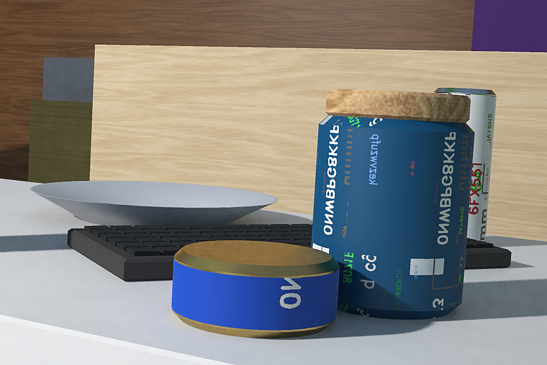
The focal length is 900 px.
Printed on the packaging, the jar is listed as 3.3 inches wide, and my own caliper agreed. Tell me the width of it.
3.3 inches
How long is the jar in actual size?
Roughly 4.7 inches
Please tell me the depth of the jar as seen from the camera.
Roughly 18.5 inches
